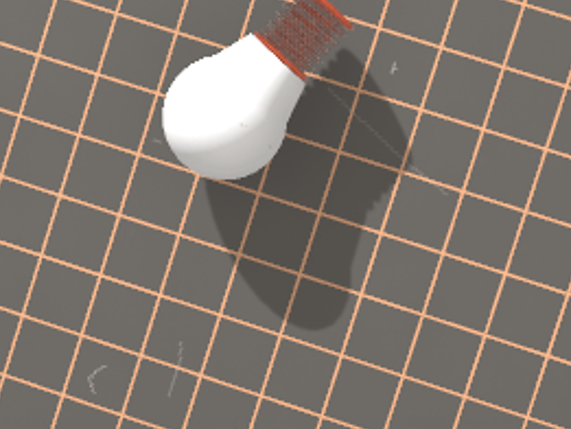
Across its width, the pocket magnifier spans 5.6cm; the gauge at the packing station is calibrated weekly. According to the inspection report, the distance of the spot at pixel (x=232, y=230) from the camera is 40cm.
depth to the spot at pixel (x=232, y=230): 40cm.
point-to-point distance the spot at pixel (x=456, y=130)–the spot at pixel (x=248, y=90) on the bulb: 6cm.
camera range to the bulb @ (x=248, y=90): 37cm.
